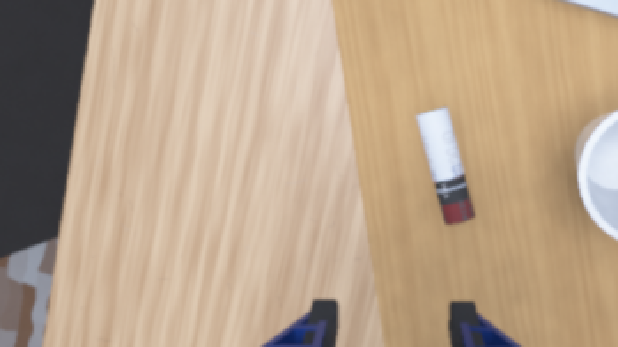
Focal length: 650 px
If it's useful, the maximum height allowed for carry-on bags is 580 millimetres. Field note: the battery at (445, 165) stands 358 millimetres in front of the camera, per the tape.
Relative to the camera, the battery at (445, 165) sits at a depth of 358 millimetres.
